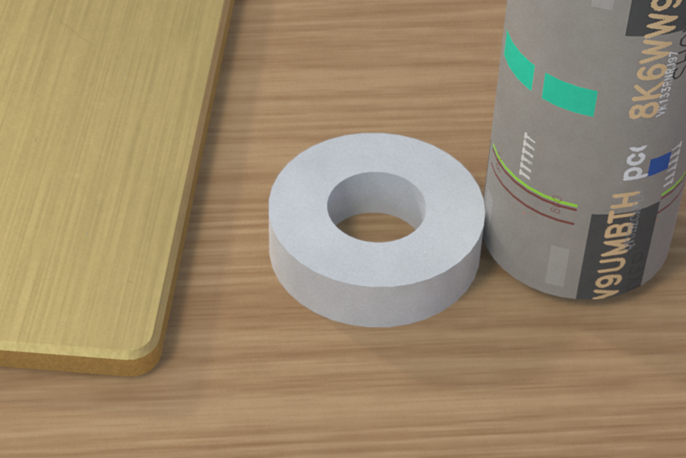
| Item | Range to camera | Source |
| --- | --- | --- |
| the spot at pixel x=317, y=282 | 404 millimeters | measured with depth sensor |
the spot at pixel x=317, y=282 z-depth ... 404 millimeters
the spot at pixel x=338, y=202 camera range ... 429 millimeters
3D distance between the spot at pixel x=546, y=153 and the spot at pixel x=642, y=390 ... 65 millimeters
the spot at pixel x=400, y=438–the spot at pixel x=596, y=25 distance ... 108 millimeters
